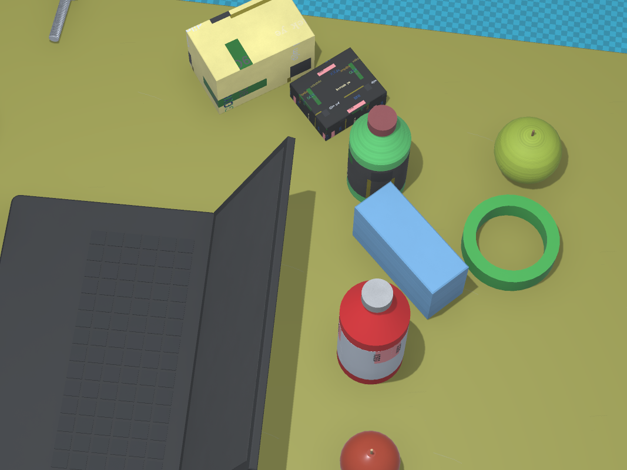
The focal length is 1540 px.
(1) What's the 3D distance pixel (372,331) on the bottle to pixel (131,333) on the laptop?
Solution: Roughly 0.9 feet.
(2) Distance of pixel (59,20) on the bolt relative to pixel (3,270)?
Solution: Roughly 1 foot.
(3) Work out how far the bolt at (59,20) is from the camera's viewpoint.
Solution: Roughly 5.8 feet.
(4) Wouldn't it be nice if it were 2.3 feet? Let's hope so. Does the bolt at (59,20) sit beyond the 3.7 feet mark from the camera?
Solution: Yes.
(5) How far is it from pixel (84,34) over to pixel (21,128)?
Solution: Roughly 0.5 feet.
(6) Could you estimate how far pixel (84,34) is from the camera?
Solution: Roughly 5.8 feet.
